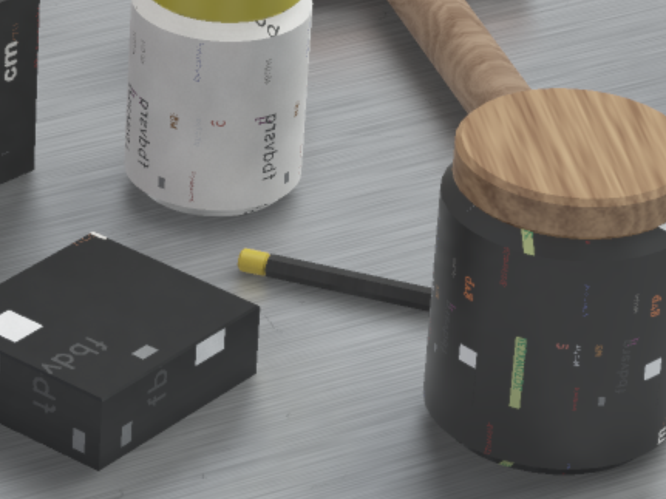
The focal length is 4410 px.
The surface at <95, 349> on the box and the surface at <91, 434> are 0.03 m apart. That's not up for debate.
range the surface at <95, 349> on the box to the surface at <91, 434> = 0.03 m
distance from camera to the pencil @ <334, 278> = 1.43 m
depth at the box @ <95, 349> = 1.34 m
